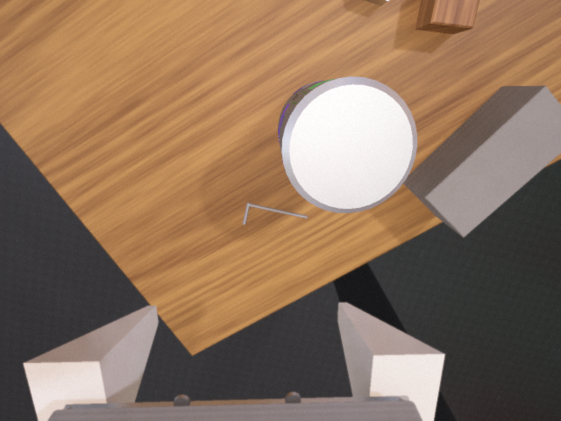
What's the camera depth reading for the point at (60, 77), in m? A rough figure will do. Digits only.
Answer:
0.28
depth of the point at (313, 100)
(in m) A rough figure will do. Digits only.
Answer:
0.19
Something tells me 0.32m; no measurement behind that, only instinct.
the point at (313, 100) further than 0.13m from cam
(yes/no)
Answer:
yes
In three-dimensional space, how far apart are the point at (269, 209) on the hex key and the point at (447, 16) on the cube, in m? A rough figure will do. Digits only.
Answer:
0.19
